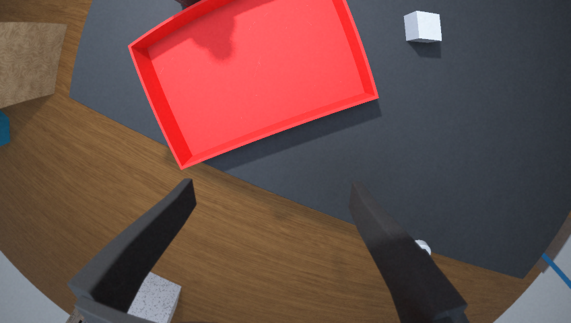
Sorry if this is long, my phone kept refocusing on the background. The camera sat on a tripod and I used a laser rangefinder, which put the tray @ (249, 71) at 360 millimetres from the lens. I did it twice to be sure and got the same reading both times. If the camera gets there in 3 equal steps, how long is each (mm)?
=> 120 millimetres
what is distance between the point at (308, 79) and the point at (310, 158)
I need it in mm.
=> 138 millimetres
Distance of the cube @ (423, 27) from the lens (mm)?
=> 285 millimetres
